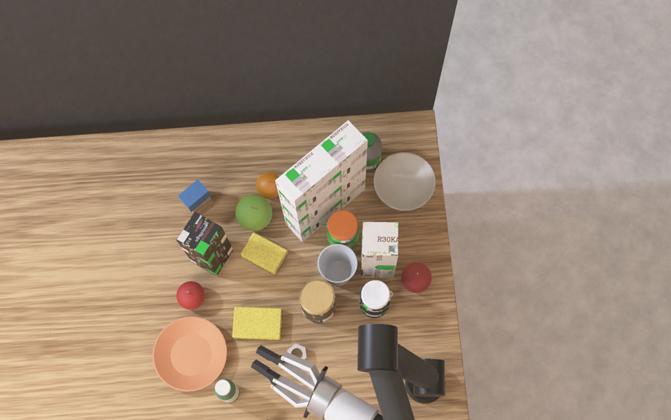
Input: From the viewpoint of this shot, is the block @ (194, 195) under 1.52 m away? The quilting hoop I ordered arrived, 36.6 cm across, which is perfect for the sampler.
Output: nope
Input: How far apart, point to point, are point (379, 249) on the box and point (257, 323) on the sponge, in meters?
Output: about 0.33 m
